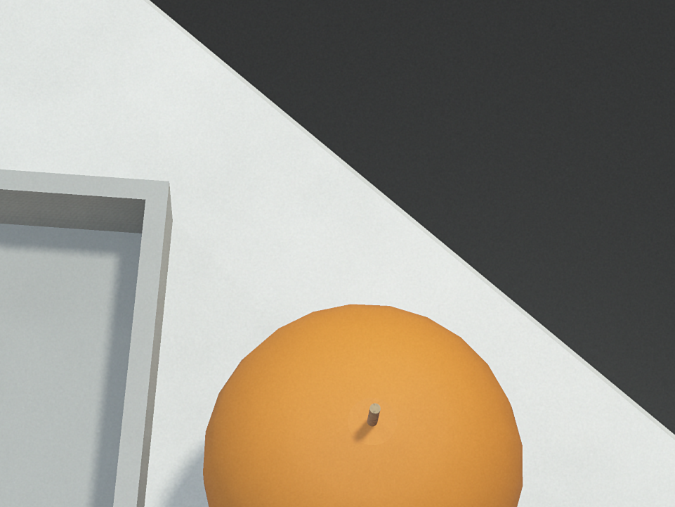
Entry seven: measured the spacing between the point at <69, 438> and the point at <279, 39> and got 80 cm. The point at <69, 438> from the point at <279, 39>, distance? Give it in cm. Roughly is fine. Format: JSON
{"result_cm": 80}
